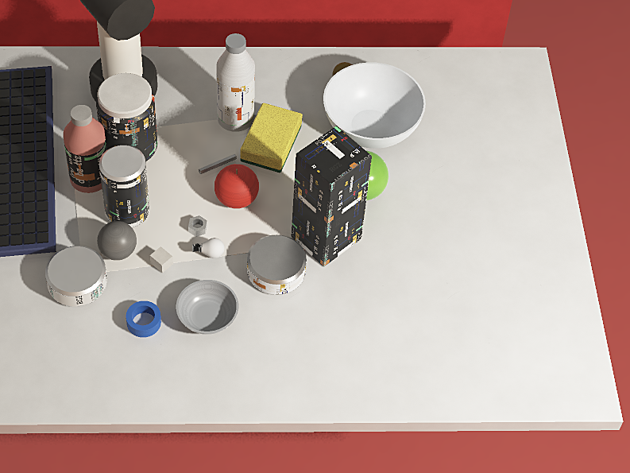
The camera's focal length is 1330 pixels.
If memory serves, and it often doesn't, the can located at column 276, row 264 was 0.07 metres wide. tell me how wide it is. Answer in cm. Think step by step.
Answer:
Depth ≈ 188.9 cm
Opposite edges: (247, 264), (306, 264)
Apparent size = 306 - 247 = 59 px
Physical size = depth × apparent size / focal length = 188.9 × 59 / 1330 = 8.4 cm
